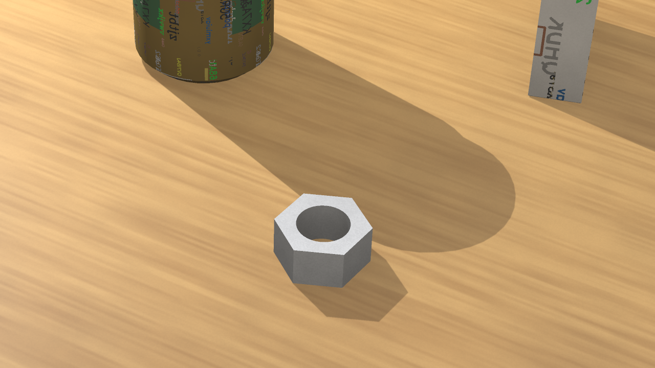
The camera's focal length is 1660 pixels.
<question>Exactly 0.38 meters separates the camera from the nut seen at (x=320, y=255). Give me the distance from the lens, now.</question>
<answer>0.38 meters</answer>
